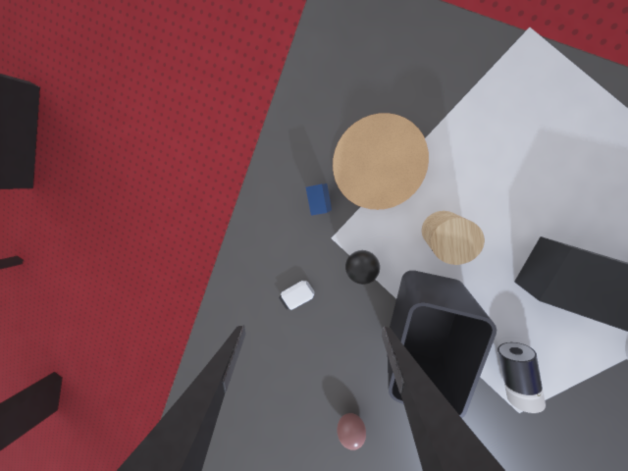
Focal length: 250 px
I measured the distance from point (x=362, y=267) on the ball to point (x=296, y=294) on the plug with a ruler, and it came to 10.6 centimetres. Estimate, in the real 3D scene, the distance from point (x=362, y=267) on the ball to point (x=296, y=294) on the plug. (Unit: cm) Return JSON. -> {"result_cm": 10.6}
